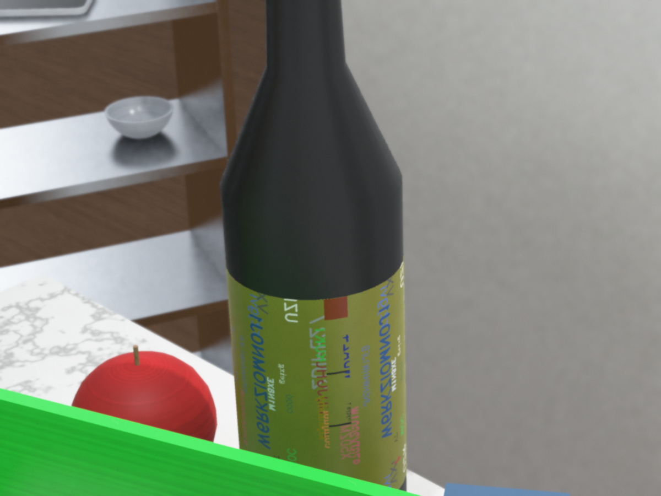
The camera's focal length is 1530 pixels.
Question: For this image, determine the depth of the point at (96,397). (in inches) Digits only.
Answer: 28.8

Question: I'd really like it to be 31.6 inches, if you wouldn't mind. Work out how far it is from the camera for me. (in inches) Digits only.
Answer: 28.8

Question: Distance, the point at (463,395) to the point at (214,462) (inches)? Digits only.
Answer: 20.7

